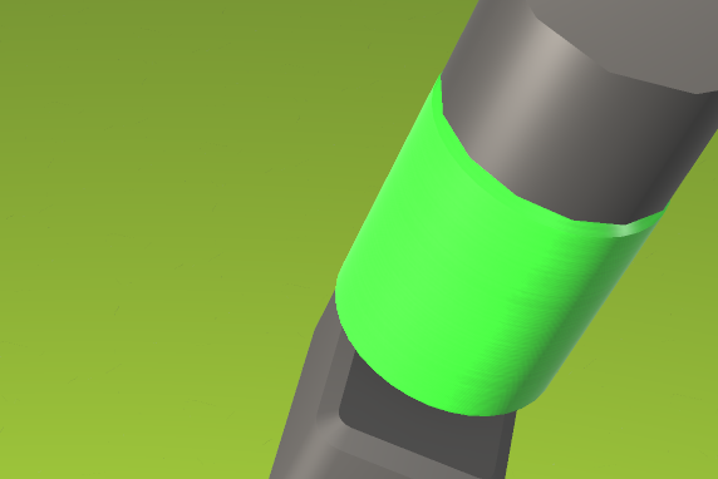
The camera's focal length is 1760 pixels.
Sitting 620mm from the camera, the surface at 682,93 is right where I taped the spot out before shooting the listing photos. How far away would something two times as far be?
1240mm

